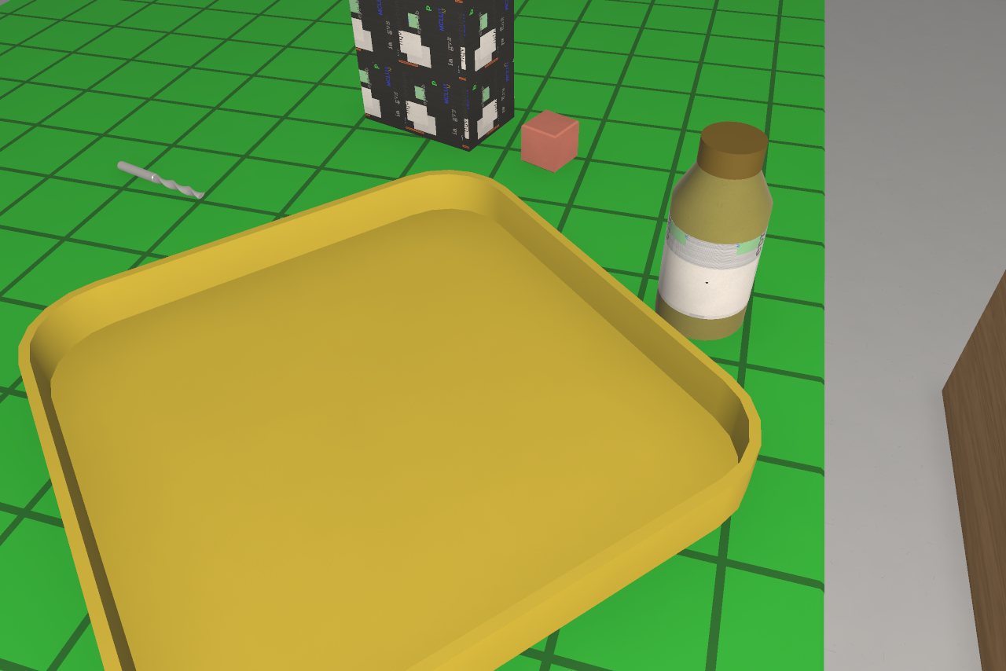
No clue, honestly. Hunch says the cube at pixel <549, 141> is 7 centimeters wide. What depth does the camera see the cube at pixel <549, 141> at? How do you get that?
True span ≈ 4.1 cm
Edge pixels: (521, 131), (577, 150)
Span in pixels = sqrt((577 - 521)^2 + (150 - 131)^2) = 59 px
Focal length ≈ 800 px
Distance = focal length * true span / span in pixels = 800 * 4.1 / 59 = 55.6 cm
